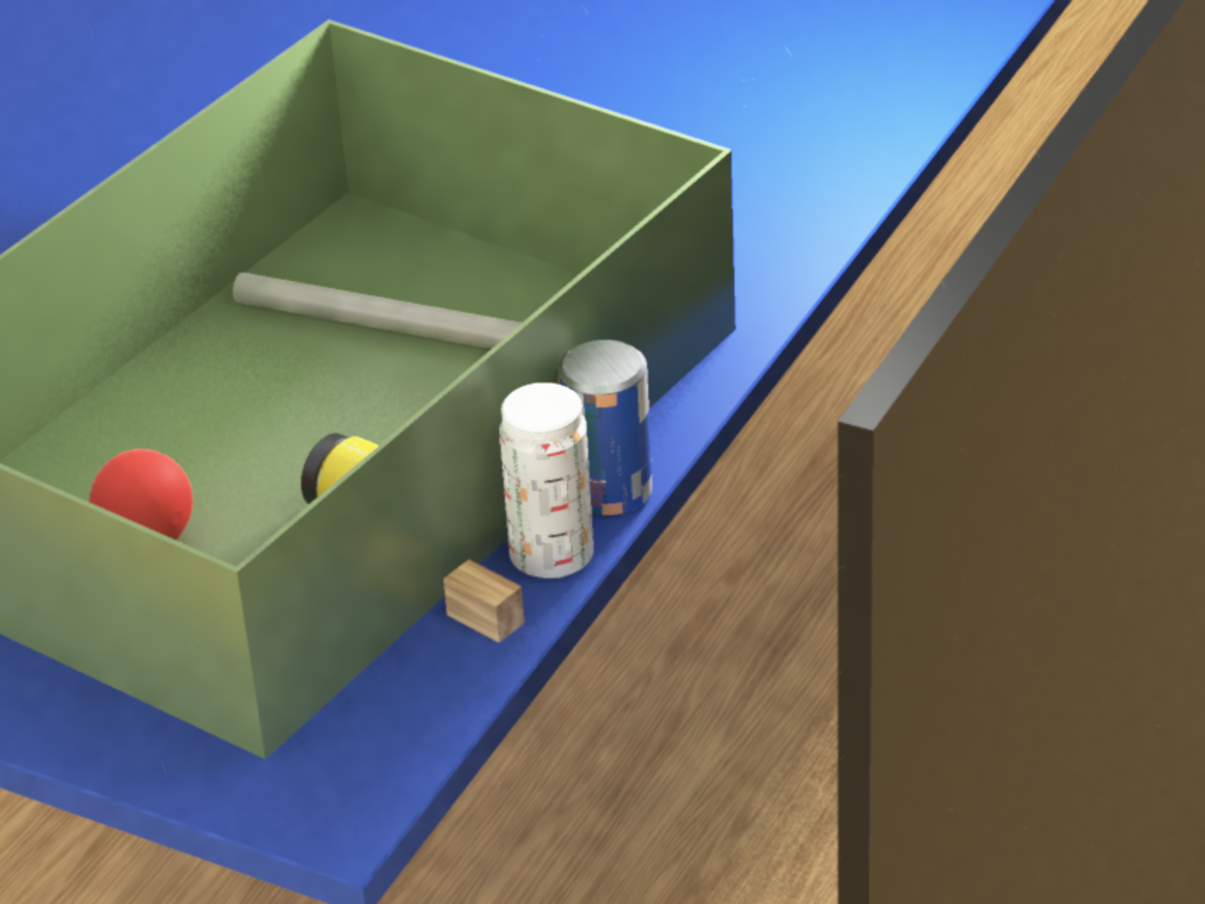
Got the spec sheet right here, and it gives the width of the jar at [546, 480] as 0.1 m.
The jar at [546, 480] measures 0.1 m across.
